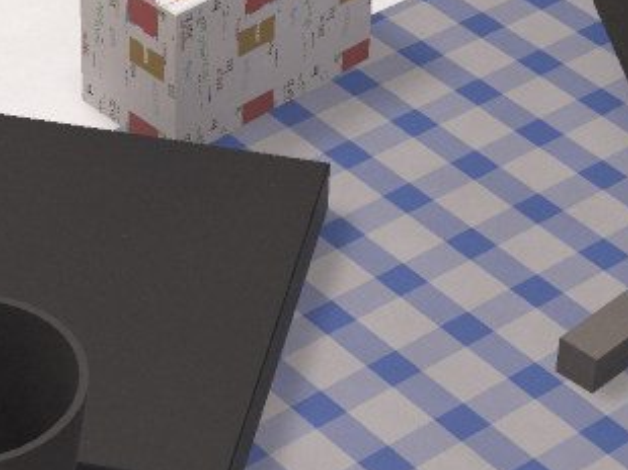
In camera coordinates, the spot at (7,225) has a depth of 39.9 in.
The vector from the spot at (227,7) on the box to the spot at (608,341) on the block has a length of 8.6 in.
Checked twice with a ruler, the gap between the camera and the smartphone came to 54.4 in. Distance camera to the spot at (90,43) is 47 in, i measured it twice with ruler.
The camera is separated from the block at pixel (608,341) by 42.1 in.
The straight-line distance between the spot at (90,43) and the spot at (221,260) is 6.3 in.
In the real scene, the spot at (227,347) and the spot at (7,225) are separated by 4.9 in, point to point.
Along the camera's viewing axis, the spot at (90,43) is 47 in out.
